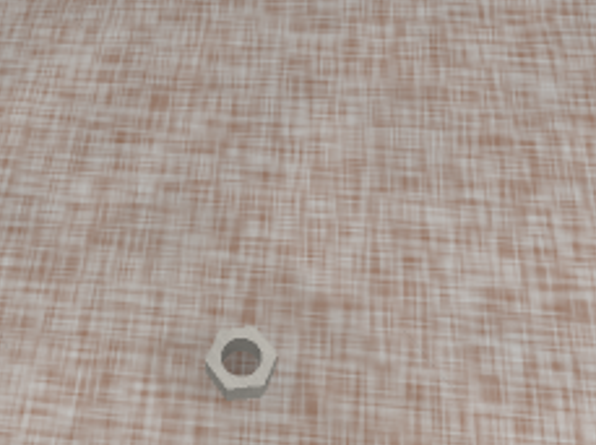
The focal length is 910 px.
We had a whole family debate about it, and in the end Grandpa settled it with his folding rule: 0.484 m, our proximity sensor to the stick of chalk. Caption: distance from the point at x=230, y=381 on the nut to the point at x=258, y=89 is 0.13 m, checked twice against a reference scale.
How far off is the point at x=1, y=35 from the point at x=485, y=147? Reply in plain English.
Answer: 0.208 m
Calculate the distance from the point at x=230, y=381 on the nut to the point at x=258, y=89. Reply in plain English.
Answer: Straight line: 0.13 m.
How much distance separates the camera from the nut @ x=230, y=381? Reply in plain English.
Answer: The camera is 0.298 m from the nut @ x=230, y=381.
